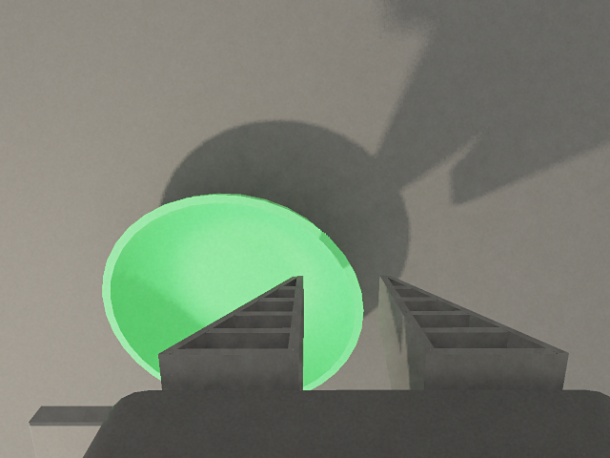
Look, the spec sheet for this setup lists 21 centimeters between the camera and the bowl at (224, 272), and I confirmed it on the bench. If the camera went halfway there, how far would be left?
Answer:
10.5 centimeters
